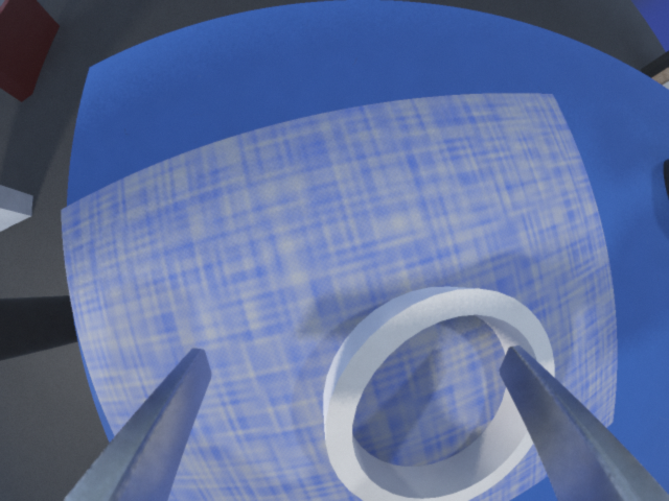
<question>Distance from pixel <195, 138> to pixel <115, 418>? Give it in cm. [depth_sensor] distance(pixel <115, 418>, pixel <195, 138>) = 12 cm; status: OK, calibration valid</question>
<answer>12 cm.</answer>
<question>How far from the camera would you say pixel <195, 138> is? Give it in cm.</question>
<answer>9.6 cm.</answer>
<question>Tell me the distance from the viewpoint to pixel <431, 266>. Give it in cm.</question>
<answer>9.7 cm.</answer>
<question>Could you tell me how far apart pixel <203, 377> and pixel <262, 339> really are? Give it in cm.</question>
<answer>2.7 cm.</answer>
